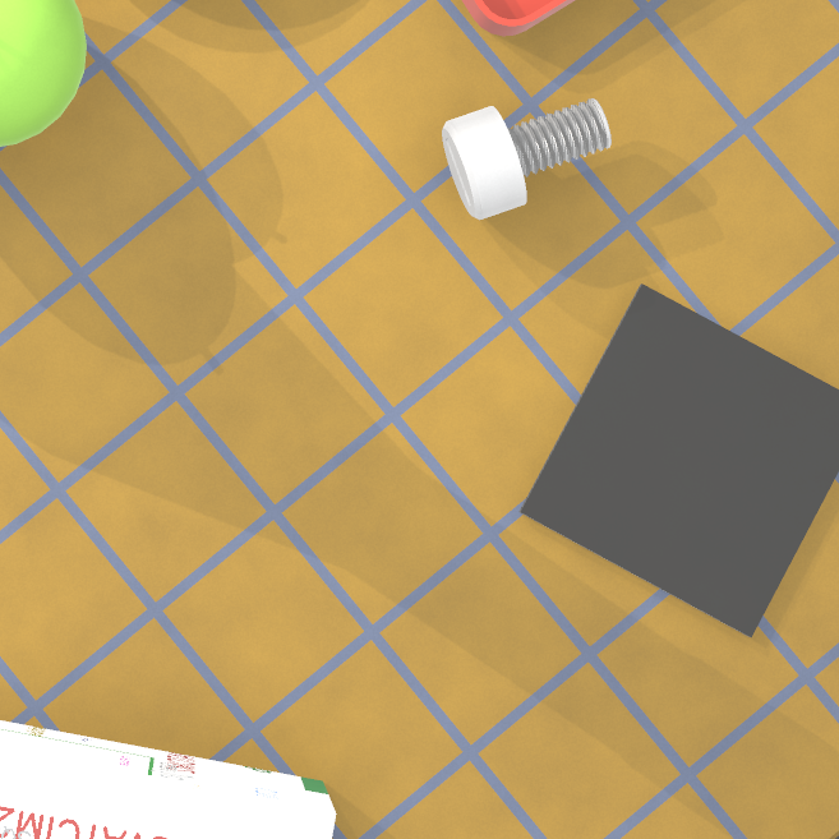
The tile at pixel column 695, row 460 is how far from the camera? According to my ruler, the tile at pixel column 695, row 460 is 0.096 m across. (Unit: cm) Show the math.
True size = 9.6 cm (your figure)
Opposite edges: (580, 398), (812, 523)
Apparent size = sqrt((812 - 580)**2 + (523 - 398)**2) = 264 px
Focal length ~ 2260 px
Distance = focal length * true size / apparent size = 2260 * 9.6 / 264 = 82.2 cm
